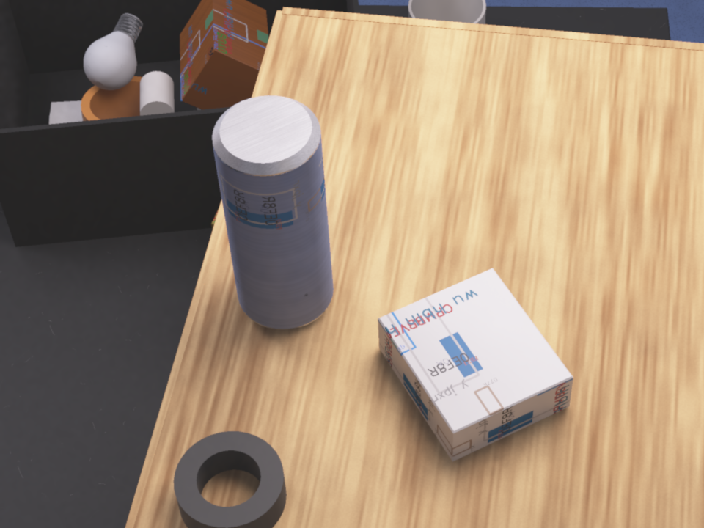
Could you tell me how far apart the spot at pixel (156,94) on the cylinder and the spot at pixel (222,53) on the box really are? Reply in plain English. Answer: The direct distance between the spot at pixel (156,94) on the cylinder and the spot at pixel (222,53) on the box works out to 8.4 cm.
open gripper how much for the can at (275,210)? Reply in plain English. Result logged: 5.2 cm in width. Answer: The can at (275,210) has a width of 5.2 cm.
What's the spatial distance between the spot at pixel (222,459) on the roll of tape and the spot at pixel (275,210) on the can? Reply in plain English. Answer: Going straight from the spot at pixel (222,459) on the roll of tape to the spot at pixel (275,210) on the can covers 13.1 cm.
